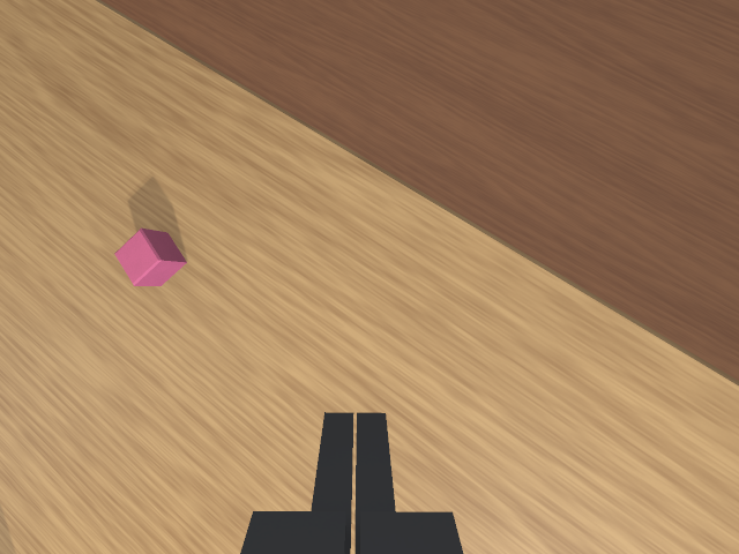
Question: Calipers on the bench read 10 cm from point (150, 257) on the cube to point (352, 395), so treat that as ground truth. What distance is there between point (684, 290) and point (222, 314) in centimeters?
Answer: 61.3 cm

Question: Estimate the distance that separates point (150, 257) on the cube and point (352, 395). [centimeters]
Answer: 10 cm

